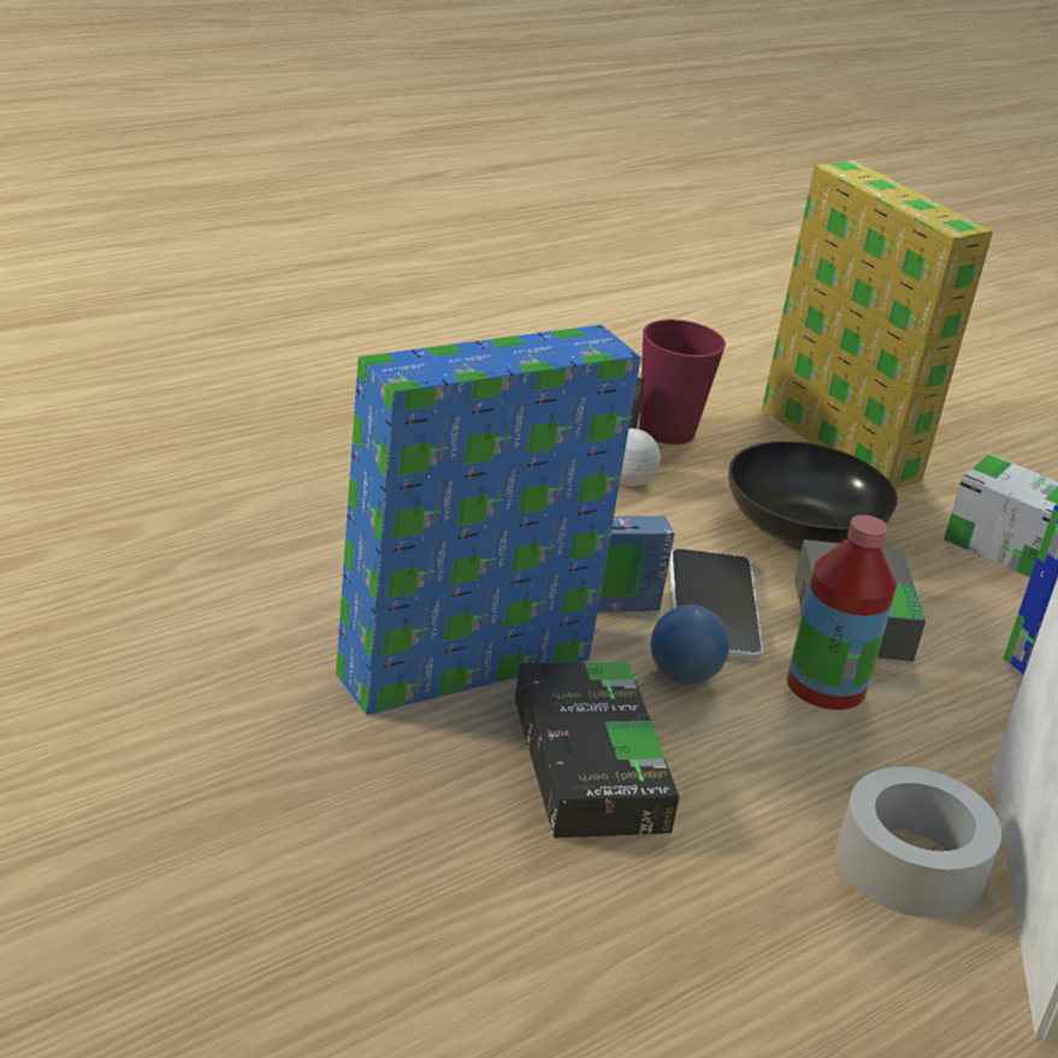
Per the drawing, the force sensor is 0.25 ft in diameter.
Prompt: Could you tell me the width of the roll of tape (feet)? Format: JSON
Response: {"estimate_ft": 0.4}

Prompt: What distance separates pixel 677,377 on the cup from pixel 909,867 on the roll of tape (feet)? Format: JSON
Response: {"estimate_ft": 2.2}

